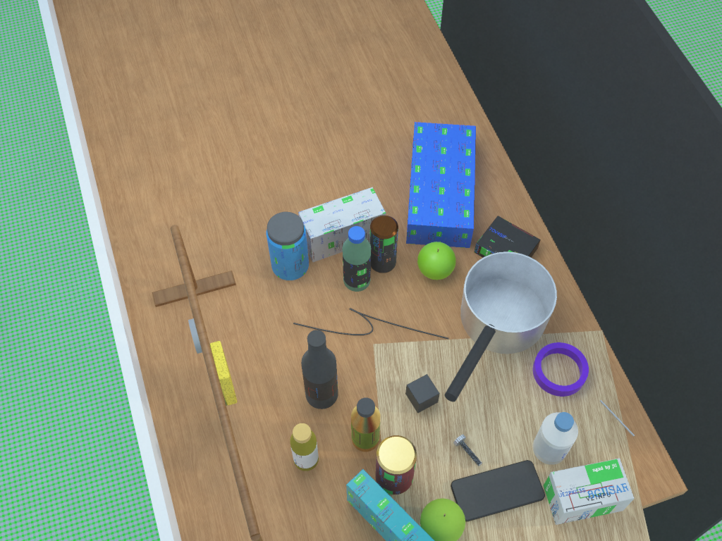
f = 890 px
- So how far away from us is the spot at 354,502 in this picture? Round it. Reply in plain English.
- 1.5 m, roughly.
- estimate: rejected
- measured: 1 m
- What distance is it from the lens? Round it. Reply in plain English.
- The depth is 1 m.
